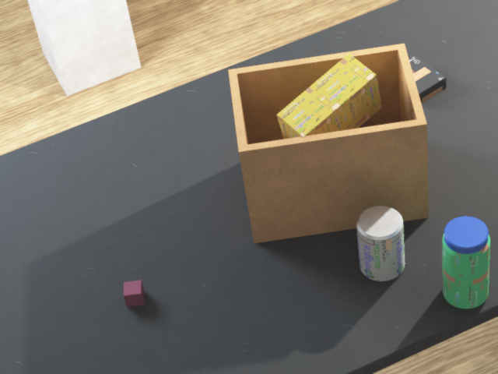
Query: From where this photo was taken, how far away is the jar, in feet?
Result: 6.5 ft.
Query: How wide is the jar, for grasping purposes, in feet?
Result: 0.2 ft.
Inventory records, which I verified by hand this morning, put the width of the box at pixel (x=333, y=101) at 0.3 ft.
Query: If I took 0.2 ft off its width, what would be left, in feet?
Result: 0.1 ft.
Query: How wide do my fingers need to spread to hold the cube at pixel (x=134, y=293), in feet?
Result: 0.1 ft.
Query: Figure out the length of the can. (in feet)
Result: 0.4 ft.
